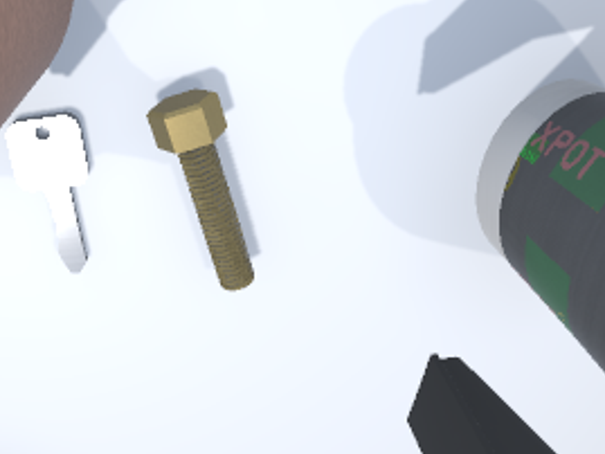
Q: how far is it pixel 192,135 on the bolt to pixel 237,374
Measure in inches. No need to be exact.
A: Just about 4 in.
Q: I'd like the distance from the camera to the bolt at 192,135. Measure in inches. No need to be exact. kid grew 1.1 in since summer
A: Somewhere near 5 in.
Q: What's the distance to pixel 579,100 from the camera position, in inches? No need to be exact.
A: Its depth is about 6 in.
